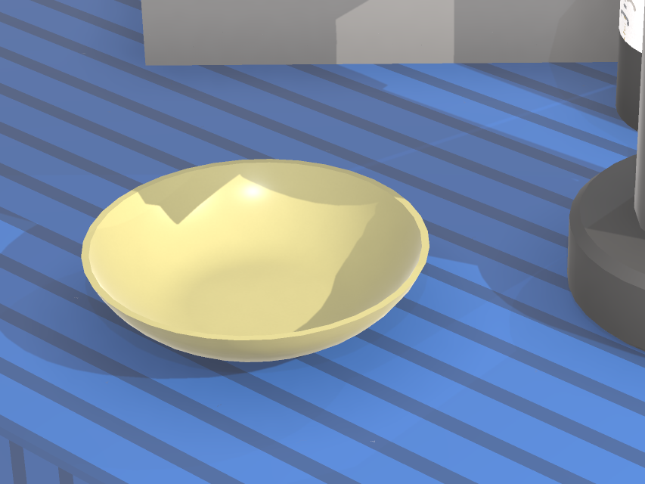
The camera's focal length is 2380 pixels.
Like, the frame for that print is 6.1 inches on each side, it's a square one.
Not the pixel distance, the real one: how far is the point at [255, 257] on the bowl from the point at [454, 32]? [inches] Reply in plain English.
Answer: Measured point to point, the point at [255, 257] on the bowl and the point at [454, 32] are 8 inches apart.
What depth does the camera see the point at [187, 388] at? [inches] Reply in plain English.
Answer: The z-distance from the camera to the point at [187, 388] is 36.1 inches.
